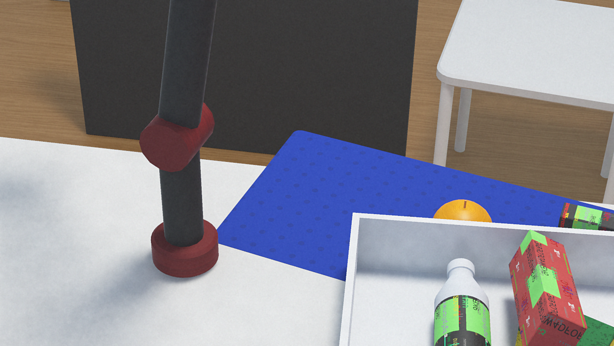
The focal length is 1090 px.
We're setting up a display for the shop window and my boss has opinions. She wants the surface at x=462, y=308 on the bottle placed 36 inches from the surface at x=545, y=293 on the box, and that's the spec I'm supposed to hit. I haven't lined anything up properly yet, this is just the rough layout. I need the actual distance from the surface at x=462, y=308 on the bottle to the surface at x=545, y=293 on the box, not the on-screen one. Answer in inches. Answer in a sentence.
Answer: From the surface at x=462, y=308 on the bottle to the surface at x=545, y=293 on the box it is 4 inches.
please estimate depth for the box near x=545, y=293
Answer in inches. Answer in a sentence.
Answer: The range from the camera to the box near x=545, y=293 is 40.4 inches.
